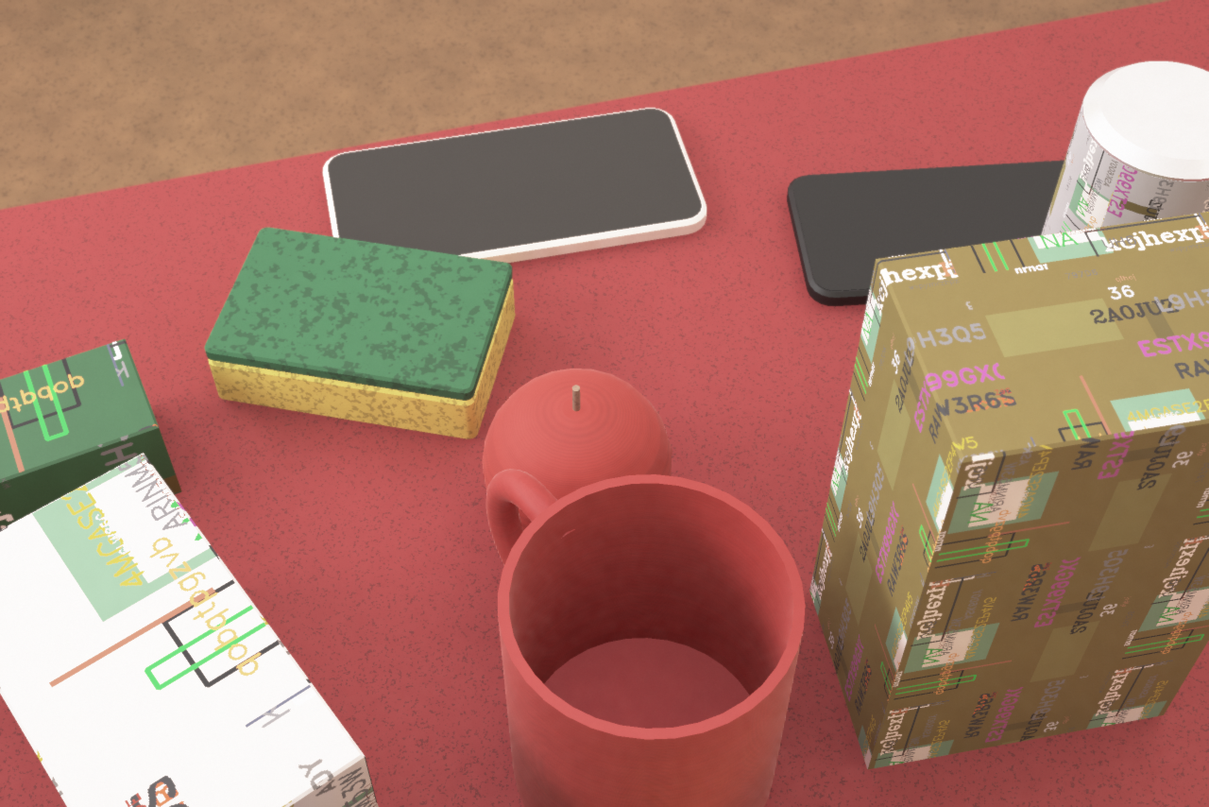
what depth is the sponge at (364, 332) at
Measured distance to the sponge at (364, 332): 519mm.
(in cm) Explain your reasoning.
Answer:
Depth = 51.9 cm (given)
No estimate is needed, so the answer is 51.9 cm.
